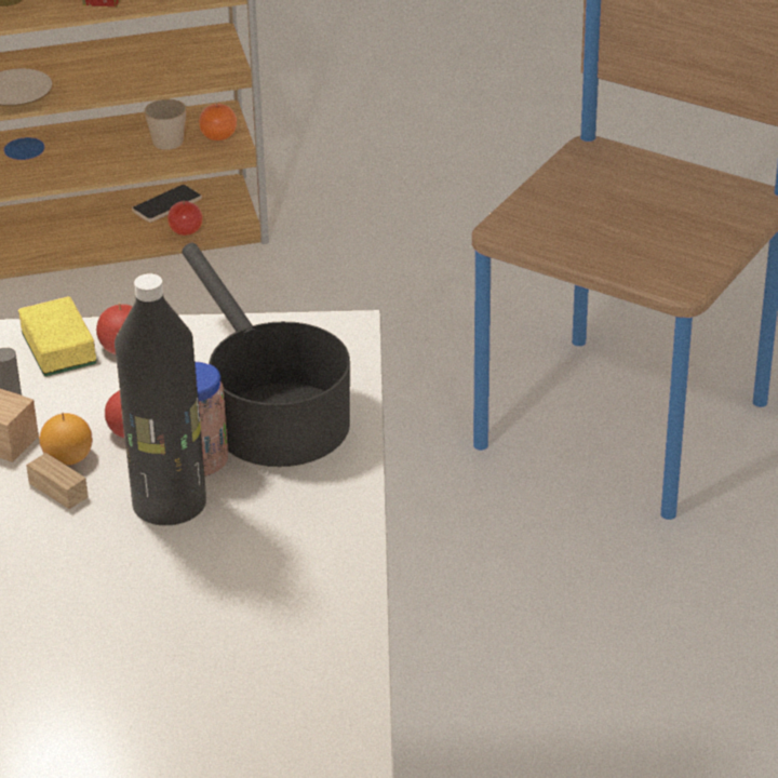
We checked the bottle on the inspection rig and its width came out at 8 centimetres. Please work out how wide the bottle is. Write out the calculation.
Real size = 8.0 cm (given)
There's nothing to calculate: the width is 8.0 cm.
